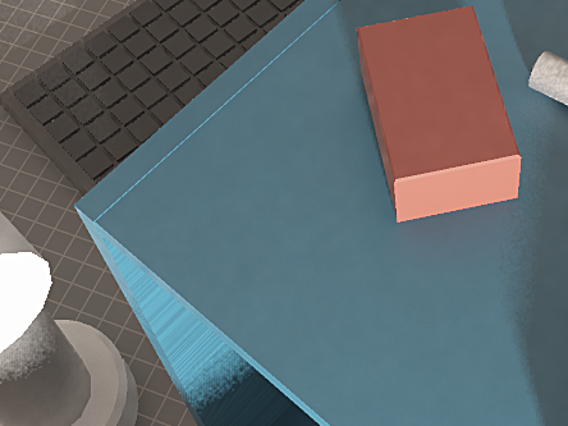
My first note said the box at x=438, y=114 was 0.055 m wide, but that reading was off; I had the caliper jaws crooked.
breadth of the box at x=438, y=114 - 0.042 m
